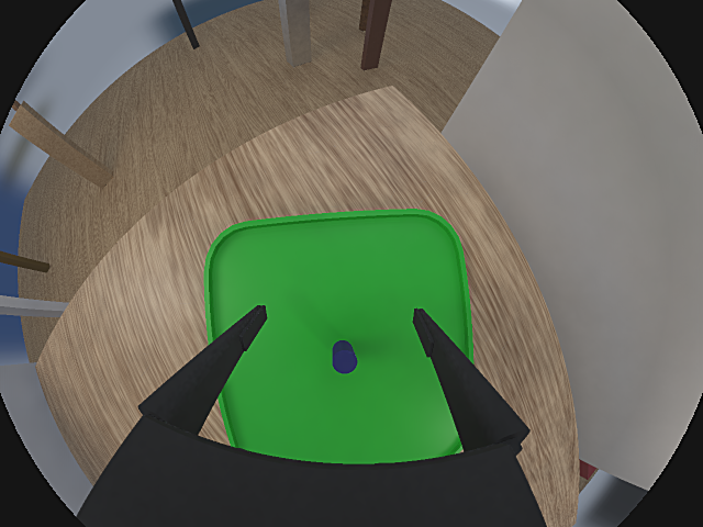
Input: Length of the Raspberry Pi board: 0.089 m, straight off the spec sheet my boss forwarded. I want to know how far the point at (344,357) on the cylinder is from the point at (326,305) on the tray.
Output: 0.063 m
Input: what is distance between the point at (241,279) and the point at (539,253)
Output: 0.636 m
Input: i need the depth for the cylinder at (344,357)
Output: 0.162 m
